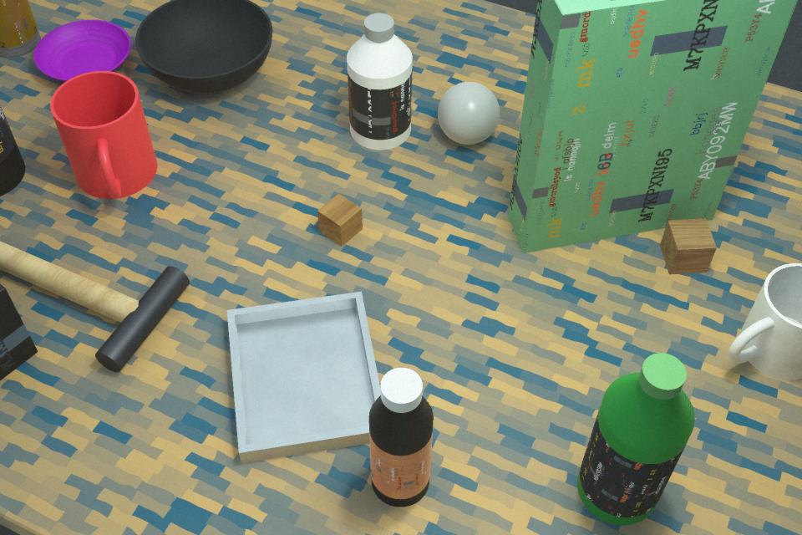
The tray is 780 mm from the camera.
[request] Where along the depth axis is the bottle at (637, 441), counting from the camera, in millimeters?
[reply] 618 mm
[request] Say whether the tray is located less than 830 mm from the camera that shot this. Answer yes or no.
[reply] Yes
